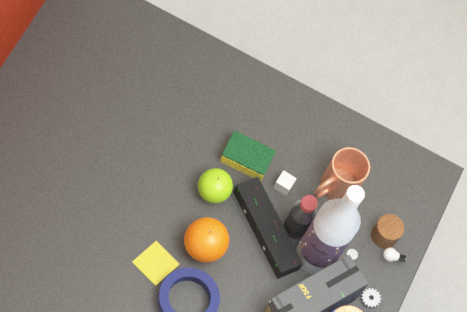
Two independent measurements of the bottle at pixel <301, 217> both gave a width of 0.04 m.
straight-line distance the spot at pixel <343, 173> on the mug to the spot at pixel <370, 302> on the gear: 0.24 m
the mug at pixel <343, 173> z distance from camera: 2.55 m
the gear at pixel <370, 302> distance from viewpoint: 2.45 m
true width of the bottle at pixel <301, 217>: 0.04 m
